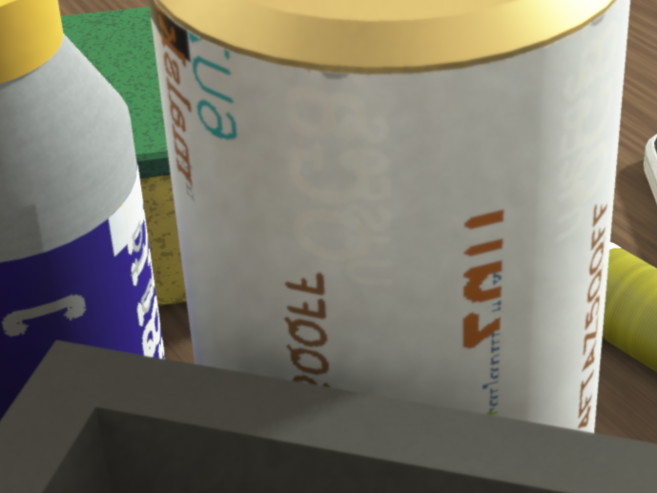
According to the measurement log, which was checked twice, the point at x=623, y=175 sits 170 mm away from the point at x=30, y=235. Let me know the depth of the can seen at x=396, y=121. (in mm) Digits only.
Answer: 177
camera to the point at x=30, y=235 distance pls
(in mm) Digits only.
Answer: 242
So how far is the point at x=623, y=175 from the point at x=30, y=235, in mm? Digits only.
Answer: 170
